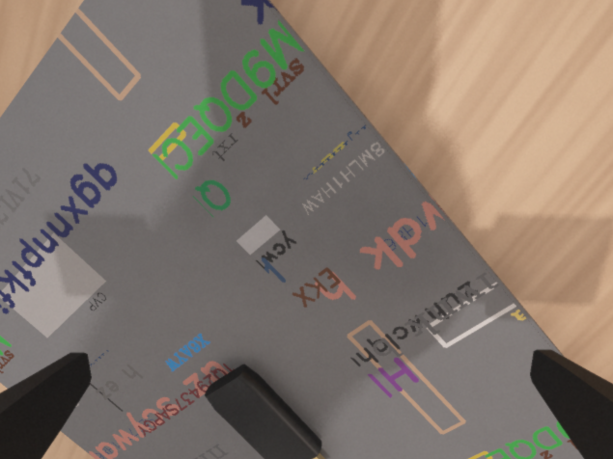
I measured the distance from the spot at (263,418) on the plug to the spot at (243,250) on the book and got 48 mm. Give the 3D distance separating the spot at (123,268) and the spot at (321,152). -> 61 mm
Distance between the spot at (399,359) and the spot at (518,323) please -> 30 mm
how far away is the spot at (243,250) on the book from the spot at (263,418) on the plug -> 48 mm
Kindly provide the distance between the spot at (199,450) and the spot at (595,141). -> 138 mm
